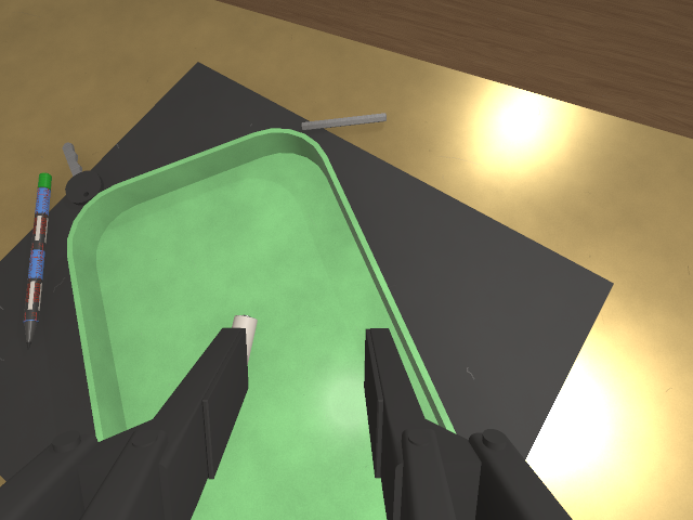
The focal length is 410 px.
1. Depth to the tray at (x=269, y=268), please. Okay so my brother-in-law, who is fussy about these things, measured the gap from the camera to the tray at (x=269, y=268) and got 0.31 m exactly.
0.31 m.
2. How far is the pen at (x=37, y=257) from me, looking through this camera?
Around 0.322 m.
